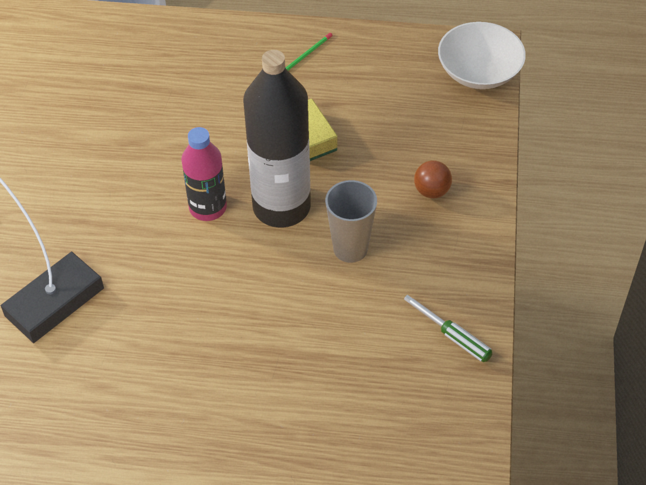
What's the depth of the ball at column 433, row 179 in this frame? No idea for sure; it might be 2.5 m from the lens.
1.88 m

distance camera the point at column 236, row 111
2.03 m

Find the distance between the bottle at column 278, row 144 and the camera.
1.74 m

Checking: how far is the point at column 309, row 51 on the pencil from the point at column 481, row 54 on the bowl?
0.28 m

